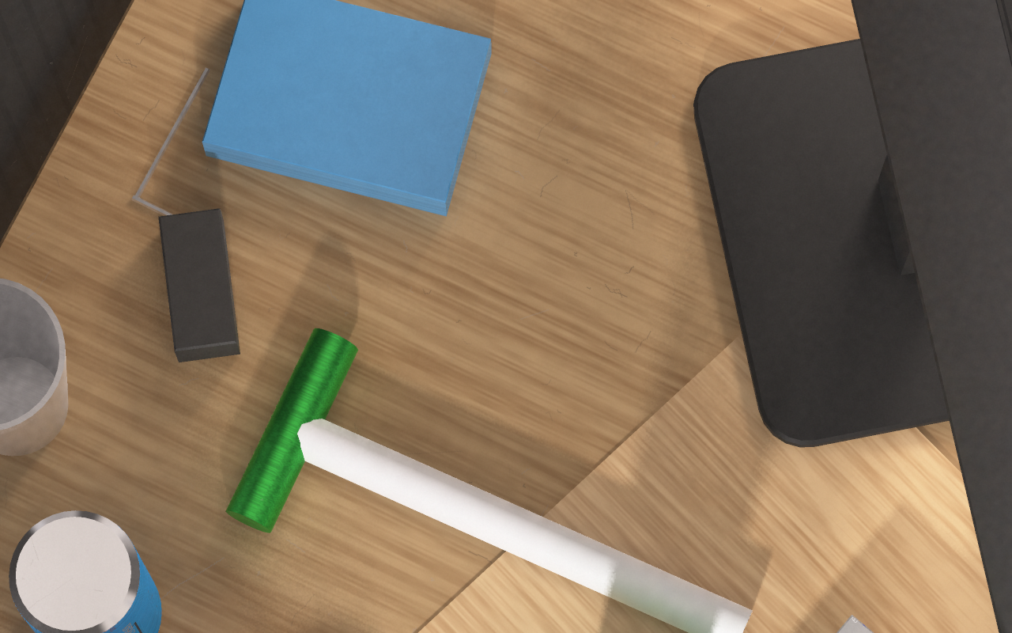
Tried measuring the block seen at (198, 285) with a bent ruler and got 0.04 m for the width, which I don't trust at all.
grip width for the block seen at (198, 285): 0.03 m.
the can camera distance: 1.79 m.
